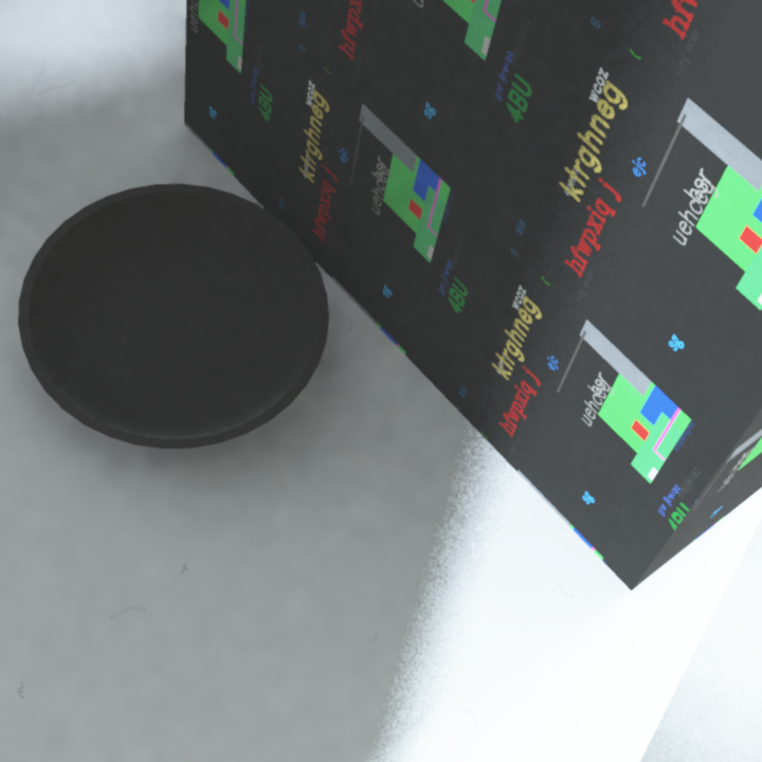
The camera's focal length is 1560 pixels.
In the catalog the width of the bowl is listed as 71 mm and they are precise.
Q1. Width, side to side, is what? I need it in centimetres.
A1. 7.1 centimeters

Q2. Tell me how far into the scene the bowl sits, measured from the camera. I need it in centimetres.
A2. approximately 37.4 centimeters

